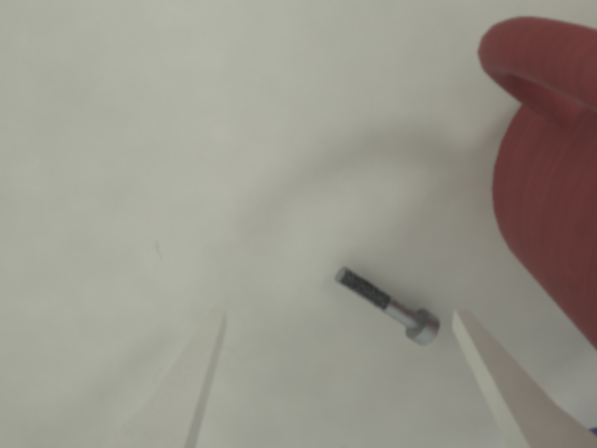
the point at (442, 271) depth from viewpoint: 168 mm
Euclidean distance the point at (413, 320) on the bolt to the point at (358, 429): 58 mm
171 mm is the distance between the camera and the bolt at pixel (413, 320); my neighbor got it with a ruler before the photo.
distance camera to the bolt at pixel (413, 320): 171 mm
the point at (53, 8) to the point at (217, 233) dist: 83 mm
